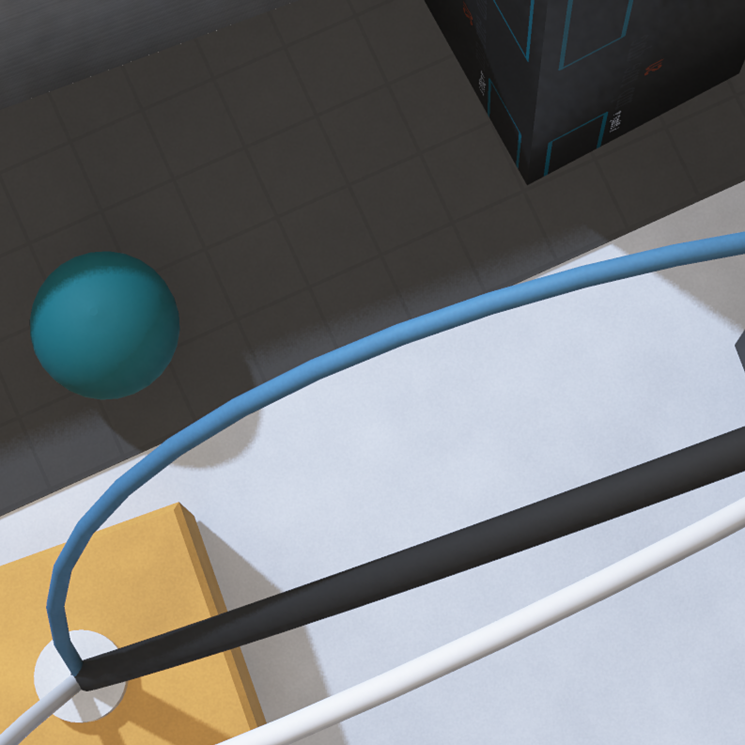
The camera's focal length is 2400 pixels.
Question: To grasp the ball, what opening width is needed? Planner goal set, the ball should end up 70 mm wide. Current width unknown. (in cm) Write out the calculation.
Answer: Distance from the camera ≈ 68.3 cm
Edges: (50, 374), (159, 276)
Apparent size = sqrt((159 - 50)^2 + (374 - 276)^2) = 147 px
Actual size = distance from the camera * apparent size / focal length = 68.3 * 147 / 2400 = 4.2 cm
